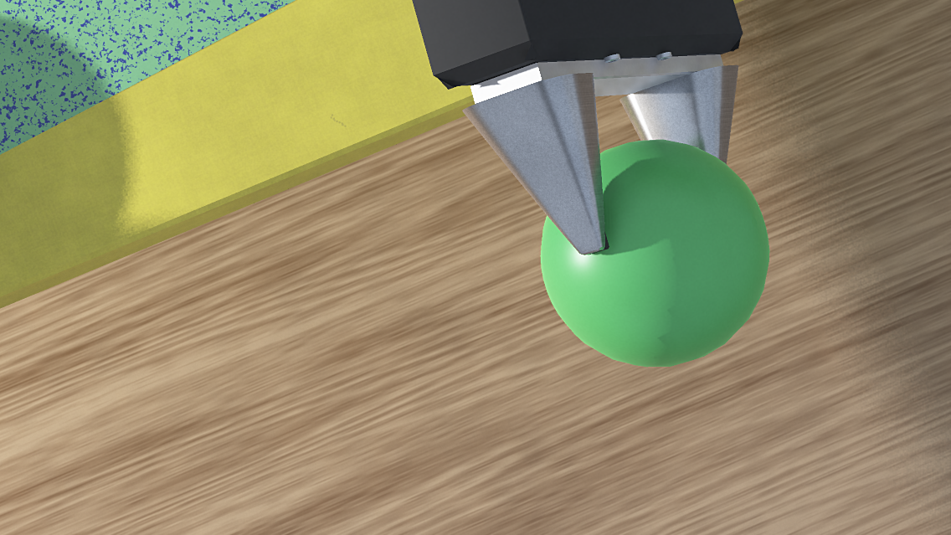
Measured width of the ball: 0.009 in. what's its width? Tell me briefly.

Roughly 2.6 in. The 0.009 in figure must have the wrong number or unit.

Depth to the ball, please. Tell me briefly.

About 31.8 in.

